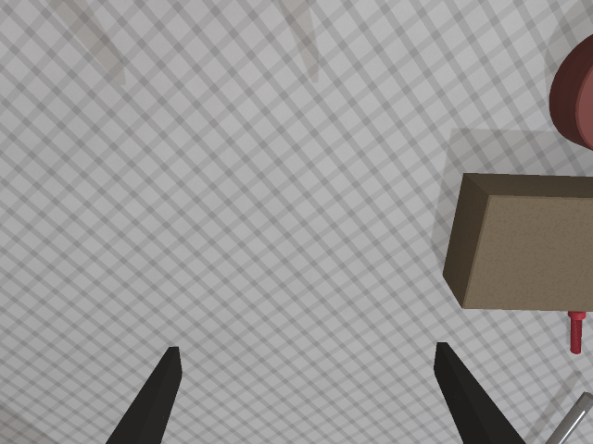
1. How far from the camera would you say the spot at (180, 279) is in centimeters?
25.2
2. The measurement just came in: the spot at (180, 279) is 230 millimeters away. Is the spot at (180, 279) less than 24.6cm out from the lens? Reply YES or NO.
YES
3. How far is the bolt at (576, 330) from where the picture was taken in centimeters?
23.8
